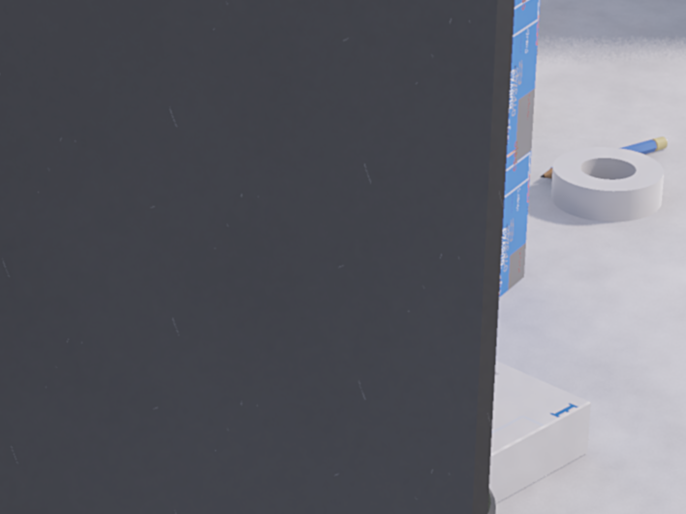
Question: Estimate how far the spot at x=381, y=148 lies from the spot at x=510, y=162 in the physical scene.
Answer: 66.8 cm

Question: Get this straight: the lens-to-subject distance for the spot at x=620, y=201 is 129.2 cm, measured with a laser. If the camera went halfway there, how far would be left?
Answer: 64.6 cm

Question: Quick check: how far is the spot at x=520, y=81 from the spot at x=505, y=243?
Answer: 8.2 cm

